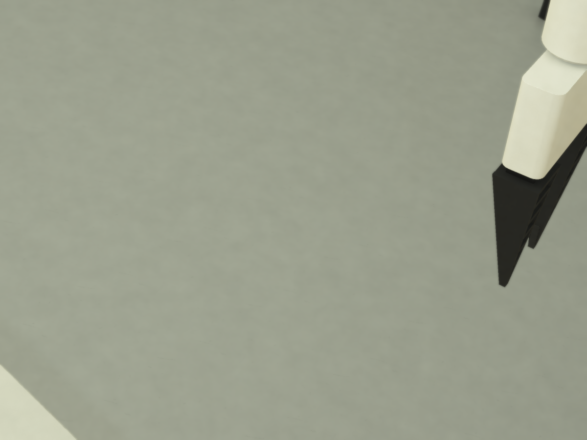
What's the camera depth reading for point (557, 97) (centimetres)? around 63 centimeters
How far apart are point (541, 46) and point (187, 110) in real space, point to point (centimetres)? around 117 centimeters
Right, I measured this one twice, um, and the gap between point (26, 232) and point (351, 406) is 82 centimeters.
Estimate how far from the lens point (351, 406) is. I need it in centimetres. around 234 centimeters
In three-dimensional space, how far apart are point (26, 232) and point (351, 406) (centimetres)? 82 centimeters
